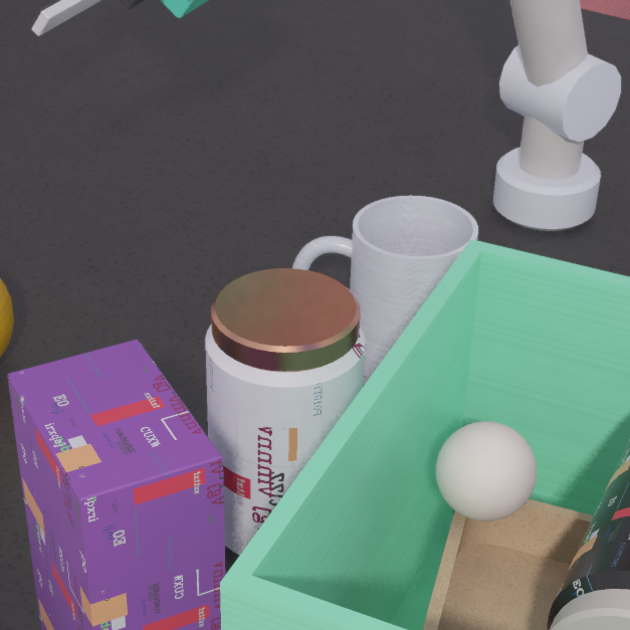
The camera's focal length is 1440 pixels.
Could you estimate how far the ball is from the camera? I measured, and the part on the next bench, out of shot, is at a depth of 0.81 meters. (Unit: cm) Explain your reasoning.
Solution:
Real size ≈ 4.2 cm
Opposite edges: (435, 471), (536, 471)
Size in the image = 536 - 435 = 101 px
Distance from the camera = focal length × real size / size in the image = 1440 × 4.2 / 101 = 59.9 cm
